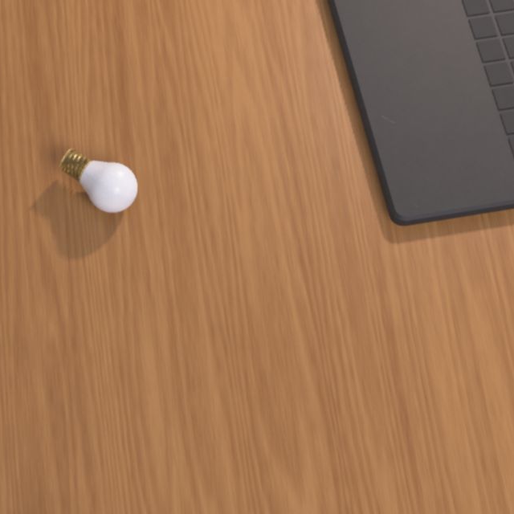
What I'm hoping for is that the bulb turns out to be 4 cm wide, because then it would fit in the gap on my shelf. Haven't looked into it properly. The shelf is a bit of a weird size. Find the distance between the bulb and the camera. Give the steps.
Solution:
Actual span: about 2.6 cm
Opposite edges: (86, 190), (114, 162)
Apparent span = sqrt((114 - 86)^2 + (190 - 162)^2) = 40 px
Focal length: about 1490 px
Distance from the camera = focal length * actual span / apparent span = 1490 * 2.6 / 40 = 96.8 cm
